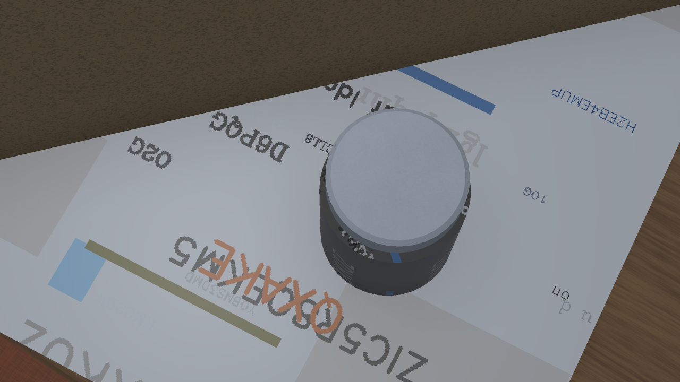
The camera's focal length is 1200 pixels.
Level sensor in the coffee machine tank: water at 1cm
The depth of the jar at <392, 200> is 47cm.
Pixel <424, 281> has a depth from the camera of 54cm.
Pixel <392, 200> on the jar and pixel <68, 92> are 15cm apart.
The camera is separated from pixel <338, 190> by 47cm.
